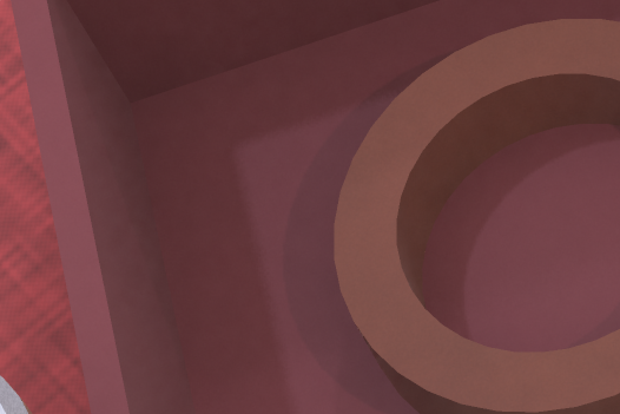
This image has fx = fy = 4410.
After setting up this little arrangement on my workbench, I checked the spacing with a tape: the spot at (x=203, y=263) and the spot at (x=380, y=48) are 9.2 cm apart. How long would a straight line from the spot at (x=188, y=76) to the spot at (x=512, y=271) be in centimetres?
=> 13.7
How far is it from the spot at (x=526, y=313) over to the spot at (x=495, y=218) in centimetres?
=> 3.6
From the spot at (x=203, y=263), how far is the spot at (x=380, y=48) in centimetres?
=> 9.2
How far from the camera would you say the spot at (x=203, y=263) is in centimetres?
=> 140.8
